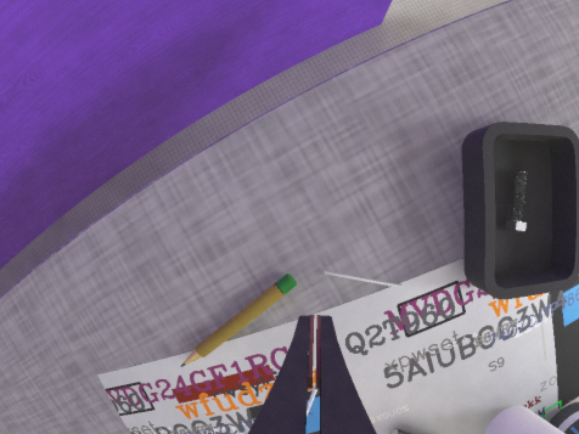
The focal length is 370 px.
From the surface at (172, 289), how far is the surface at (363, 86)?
Approximately 20.2 centimeters.

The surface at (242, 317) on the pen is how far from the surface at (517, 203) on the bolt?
It comes to 21.5 centimeters.

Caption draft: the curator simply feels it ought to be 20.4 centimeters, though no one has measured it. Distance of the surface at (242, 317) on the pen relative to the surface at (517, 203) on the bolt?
The distance is about 21.5 centimeters.

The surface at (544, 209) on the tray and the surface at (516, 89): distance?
Around 9.8 centimeters.

